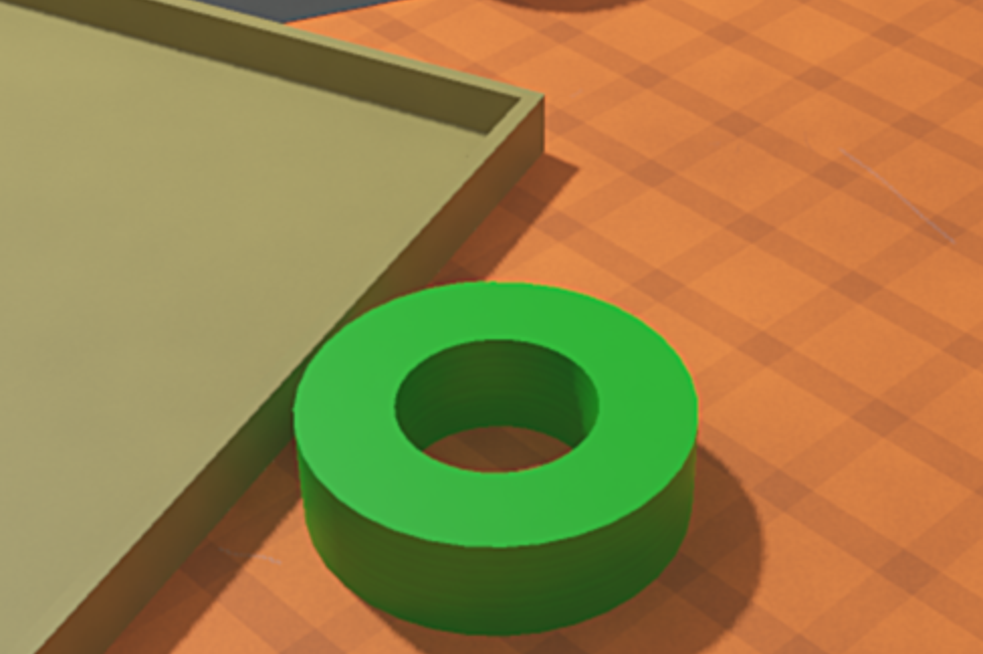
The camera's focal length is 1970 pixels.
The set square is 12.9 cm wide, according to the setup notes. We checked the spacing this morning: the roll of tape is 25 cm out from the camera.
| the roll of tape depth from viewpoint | 25 cm. |
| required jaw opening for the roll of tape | 5.2 cm. |
